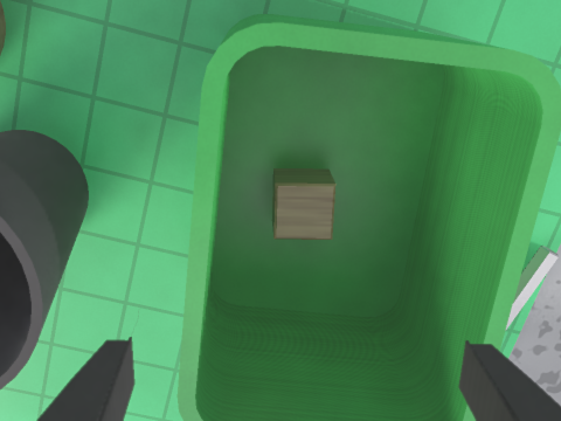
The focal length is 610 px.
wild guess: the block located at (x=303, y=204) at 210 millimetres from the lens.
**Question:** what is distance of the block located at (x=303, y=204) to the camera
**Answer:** 234 millimetres

